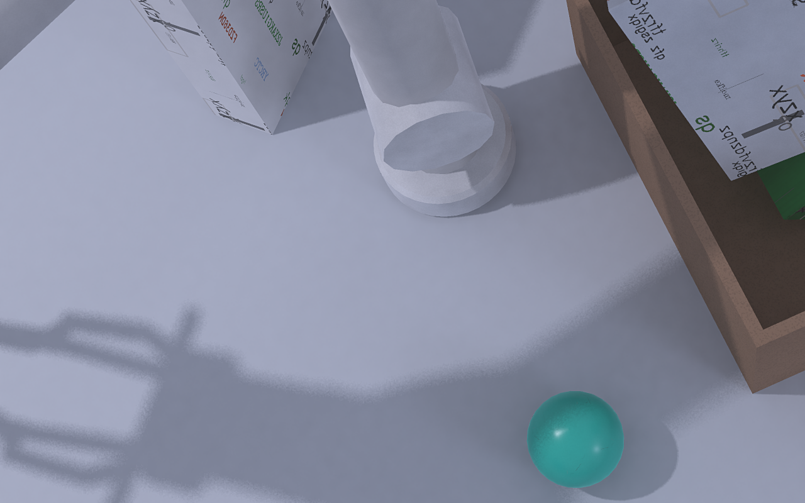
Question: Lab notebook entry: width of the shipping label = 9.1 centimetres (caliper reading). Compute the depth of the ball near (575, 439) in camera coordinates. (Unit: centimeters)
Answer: Maybe 100.9 centimetres.

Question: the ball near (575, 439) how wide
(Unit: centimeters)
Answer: 6.5 centimetres

